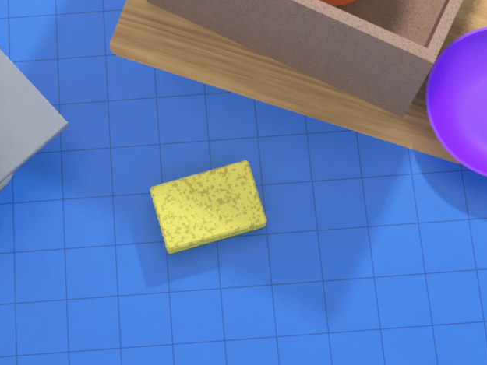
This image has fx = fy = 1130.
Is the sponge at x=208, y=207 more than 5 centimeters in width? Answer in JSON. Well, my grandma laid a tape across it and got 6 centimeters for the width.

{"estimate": true}

